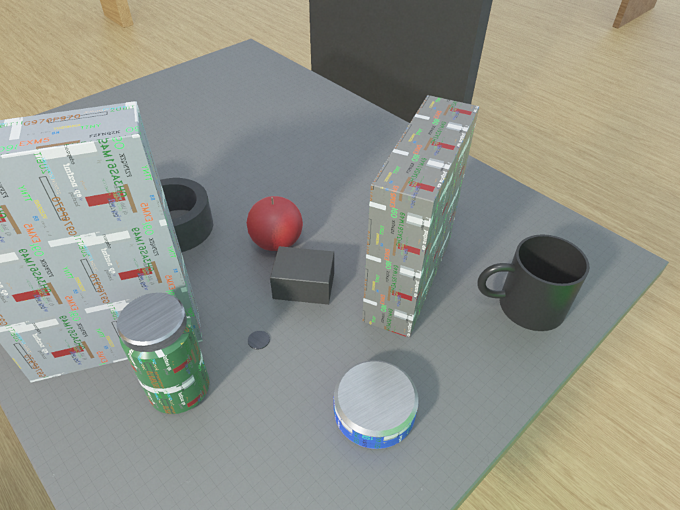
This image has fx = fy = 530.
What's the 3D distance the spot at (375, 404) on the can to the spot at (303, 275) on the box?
Roughly 184 millimetres
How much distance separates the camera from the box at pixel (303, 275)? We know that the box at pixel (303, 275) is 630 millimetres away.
630 millimetres
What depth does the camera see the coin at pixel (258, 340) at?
Roughly 611 millimetres
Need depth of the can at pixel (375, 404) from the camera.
Roughly 519 millimetres
